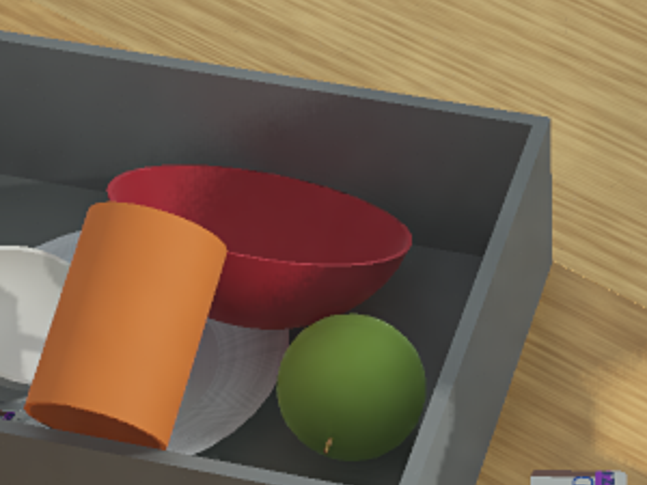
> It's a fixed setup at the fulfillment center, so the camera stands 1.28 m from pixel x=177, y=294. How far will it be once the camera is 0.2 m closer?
1.08 m
